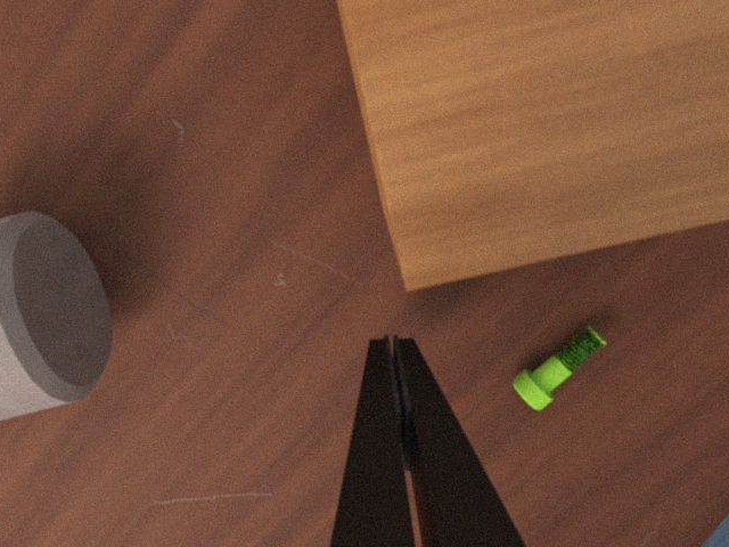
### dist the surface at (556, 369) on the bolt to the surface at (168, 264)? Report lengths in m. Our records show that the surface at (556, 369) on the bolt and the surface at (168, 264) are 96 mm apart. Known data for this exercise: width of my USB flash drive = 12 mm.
0.096 metres

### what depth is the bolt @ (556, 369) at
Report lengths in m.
0.152 metres

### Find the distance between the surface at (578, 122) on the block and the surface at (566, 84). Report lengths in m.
0.005 metres

